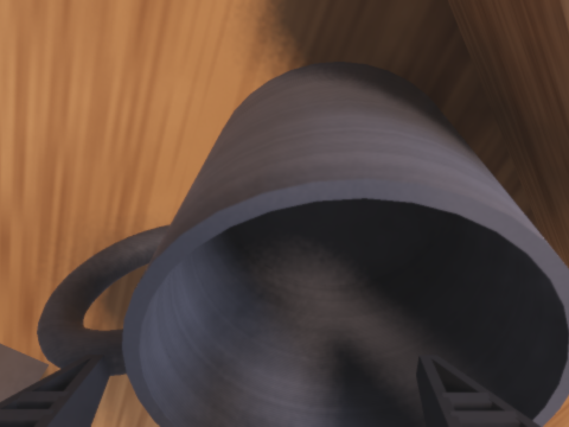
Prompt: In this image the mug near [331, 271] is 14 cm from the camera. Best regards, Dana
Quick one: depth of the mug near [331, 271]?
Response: The camera is 14 cm from the mug near [331, 271].

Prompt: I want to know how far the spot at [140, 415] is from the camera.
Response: The depth is 19 cm.

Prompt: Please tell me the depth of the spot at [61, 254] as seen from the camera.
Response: The camera is 15 cm from the spot at [61, 254].

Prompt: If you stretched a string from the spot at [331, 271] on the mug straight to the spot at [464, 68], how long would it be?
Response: I get 7 cm.

